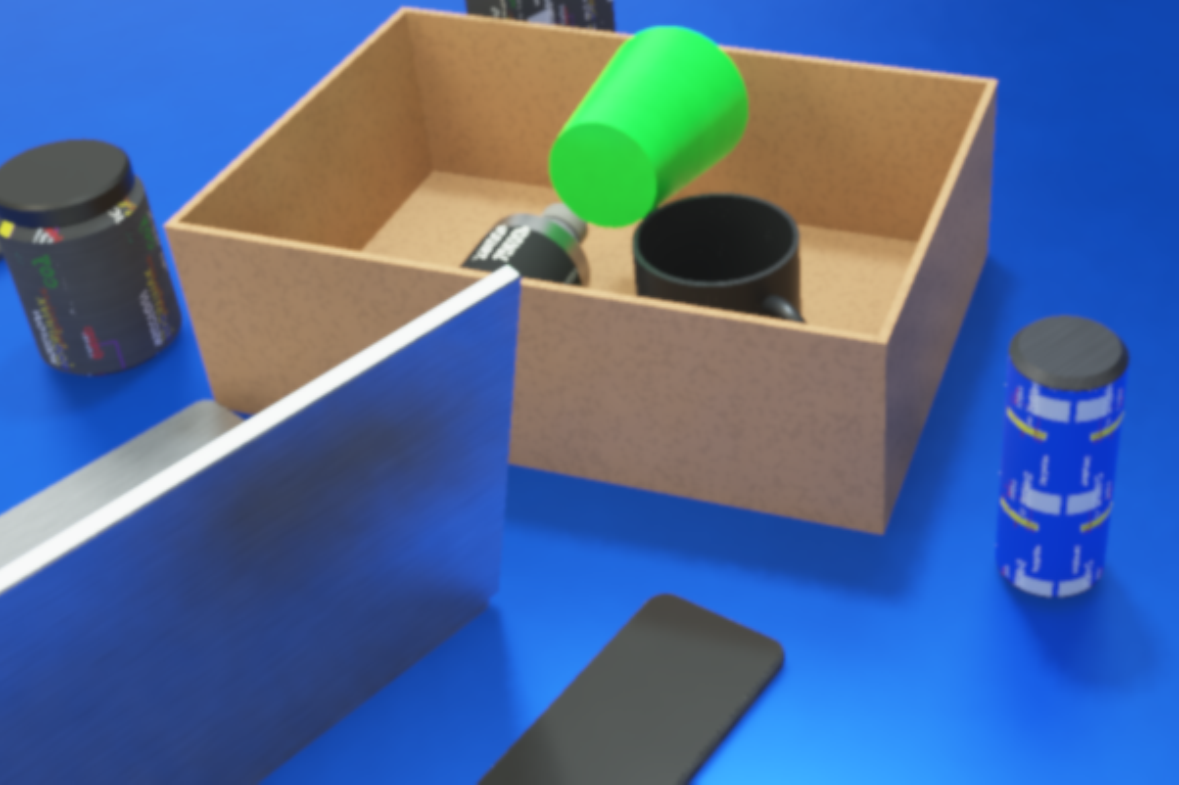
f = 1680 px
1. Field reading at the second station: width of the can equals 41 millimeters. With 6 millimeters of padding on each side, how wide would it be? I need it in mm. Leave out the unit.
53
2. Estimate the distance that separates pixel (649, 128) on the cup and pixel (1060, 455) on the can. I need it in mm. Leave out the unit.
231
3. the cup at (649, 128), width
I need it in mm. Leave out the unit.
59
